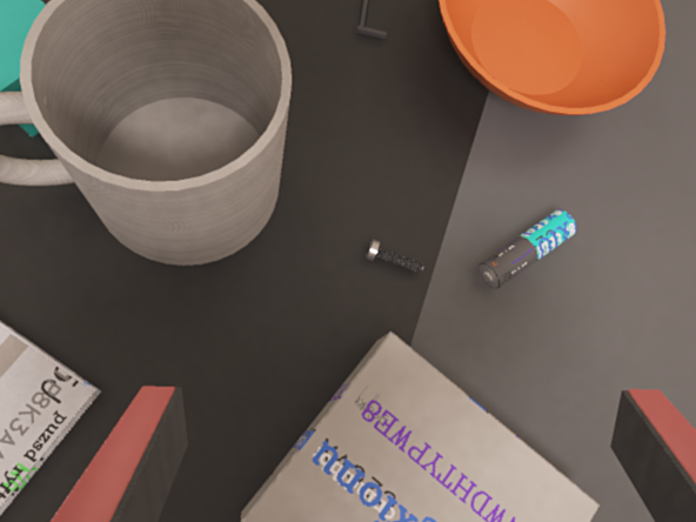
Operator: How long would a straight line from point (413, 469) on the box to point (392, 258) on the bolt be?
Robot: Approximately 9.2 centimeters
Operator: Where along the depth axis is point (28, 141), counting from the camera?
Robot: Approximately 26.9 centimeters
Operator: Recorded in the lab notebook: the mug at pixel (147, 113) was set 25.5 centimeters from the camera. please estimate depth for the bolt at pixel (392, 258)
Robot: Approximately 25.3 centimeters
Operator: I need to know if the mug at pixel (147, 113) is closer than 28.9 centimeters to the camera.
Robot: Yes
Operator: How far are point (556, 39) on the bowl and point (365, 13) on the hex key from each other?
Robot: Approximately 9.6 centimeters
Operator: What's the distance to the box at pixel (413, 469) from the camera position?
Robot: Approximately 21.1 centimeters
